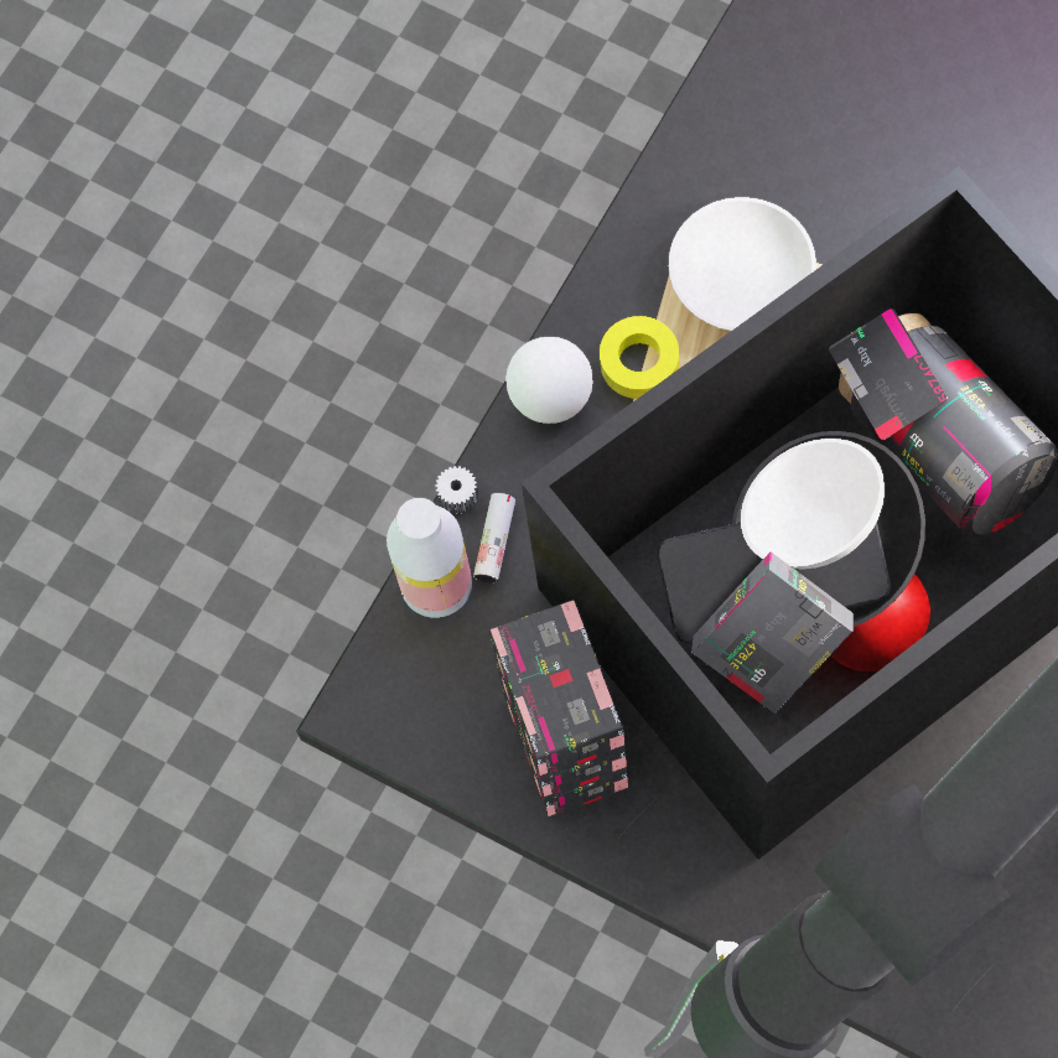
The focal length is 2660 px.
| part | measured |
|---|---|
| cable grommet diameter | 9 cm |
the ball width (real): 6 cm
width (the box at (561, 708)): 7 cm
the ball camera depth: 196 cm
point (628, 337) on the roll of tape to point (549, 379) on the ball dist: 9 cm
